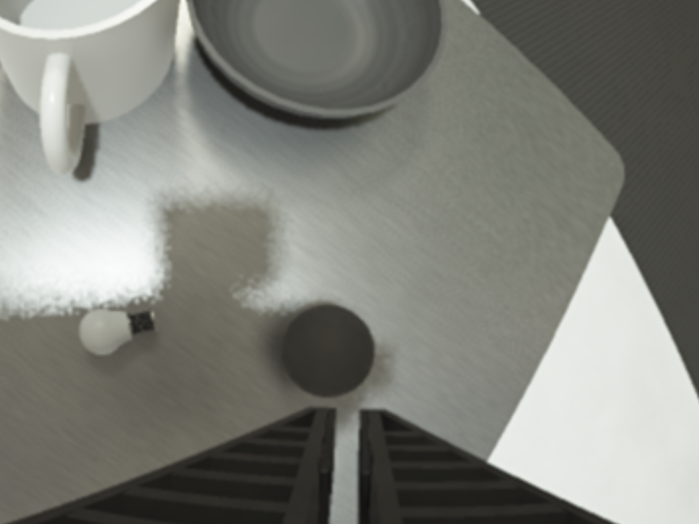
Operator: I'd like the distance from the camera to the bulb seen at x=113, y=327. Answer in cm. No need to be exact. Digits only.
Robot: 22
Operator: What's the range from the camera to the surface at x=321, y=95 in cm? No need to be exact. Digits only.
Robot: 27
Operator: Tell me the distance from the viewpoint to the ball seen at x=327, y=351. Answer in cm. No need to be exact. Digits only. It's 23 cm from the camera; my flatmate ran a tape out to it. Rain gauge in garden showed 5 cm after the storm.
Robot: 23
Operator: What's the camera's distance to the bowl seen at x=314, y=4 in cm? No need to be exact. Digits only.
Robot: 29
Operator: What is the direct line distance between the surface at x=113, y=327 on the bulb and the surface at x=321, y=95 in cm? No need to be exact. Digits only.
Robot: 15
